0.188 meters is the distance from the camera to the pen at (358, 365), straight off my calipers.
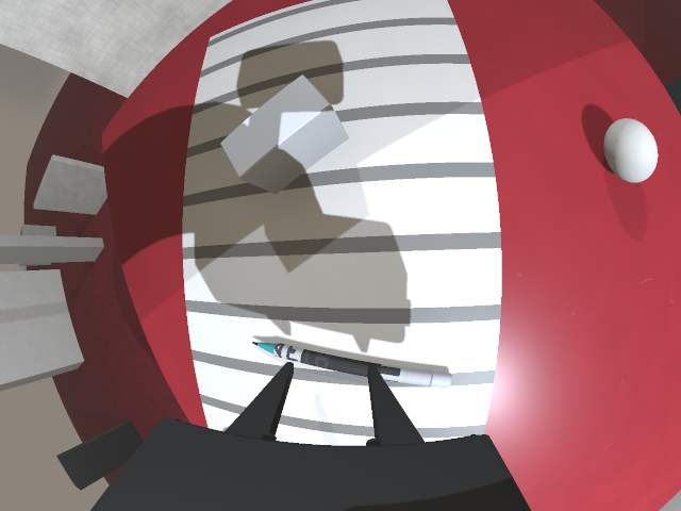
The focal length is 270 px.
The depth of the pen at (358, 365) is 0.188 meters.
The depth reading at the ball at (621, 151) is 0.112 meters.
